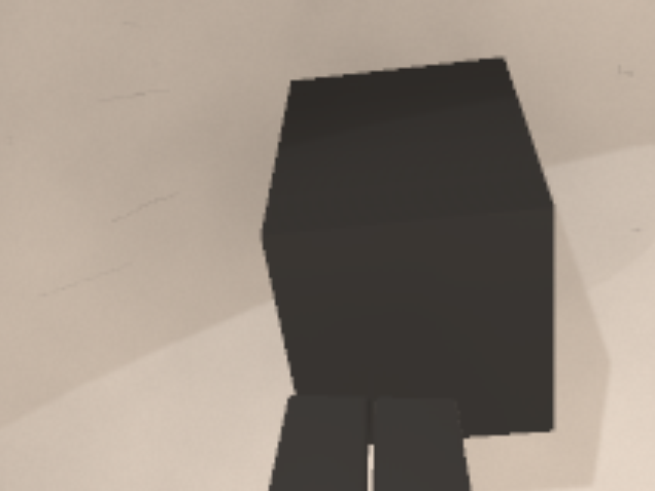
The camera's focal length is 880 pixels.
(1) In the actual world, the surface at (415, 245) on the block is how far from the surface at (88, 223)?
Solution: Around 67mm.
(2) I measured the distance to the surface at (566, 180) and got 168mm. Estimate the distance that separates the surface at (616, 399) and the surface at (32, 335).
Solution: Around 117mm.
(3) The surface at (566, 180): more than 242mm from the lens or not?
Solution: No.
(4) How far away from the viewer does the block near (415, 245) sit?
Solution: Around 115mm.
